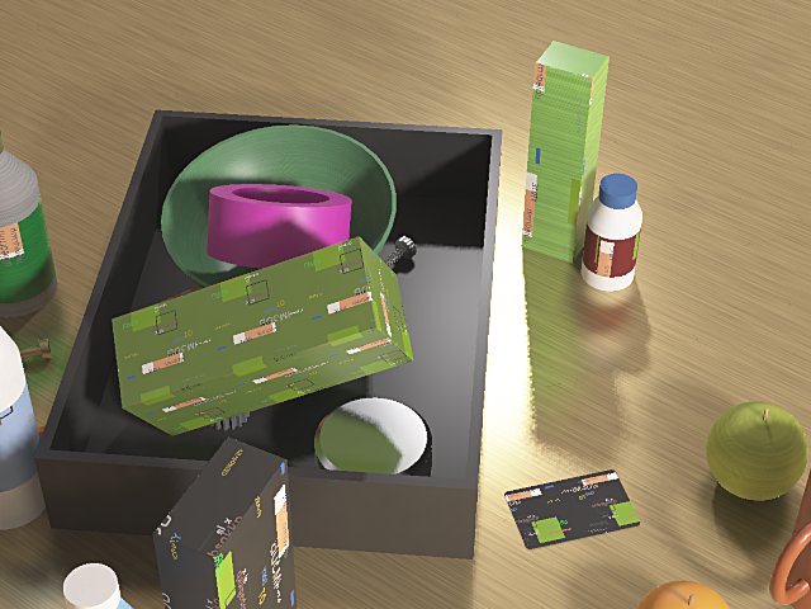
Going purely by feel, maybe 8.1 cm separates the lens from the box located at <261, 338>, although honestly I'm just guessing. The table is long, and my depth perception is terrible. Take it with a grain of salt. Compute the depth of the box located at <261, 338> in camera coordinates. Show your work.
Real size ≈ 20.9 cm
Edges: (119, 381), (400, 294)
Size in pixels = √((400 - 119)² + (381 - 294)²) = 294 px
Focal length ≈ 1550 px
Distance = focal length · real size / size in pixels = 1550 · 20.9 / 294 = 110.2 cm
